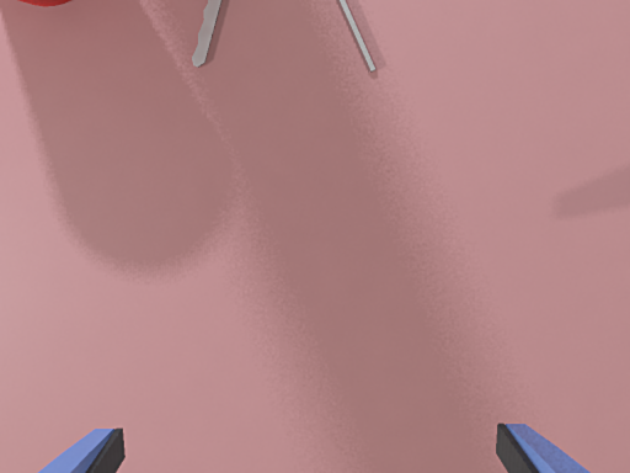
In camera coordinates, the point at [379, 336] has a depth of 24.7 centimeters.
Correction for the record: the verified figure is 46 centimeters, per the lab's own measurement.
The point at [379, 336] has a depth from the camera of 46 centimeters.
